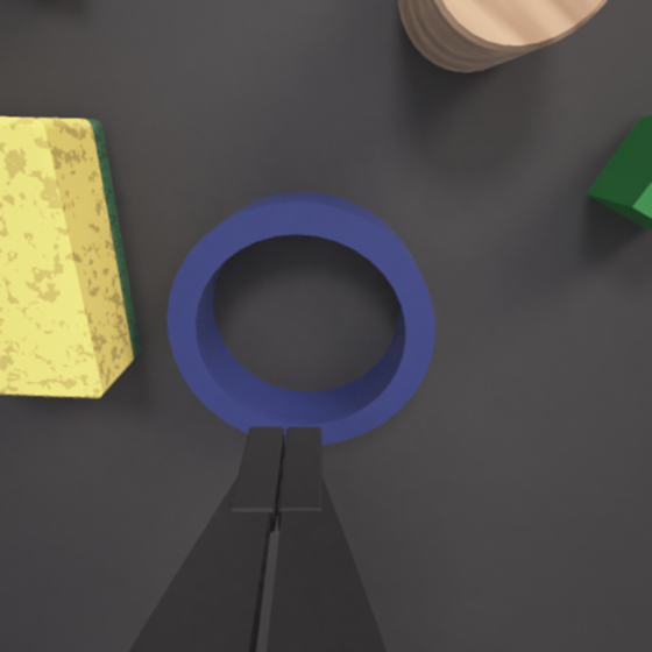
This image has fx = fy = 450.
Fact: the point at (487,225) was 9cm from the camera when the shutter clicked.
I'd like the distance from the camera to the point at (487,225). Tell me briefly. 9cm, going by the figure you gave.
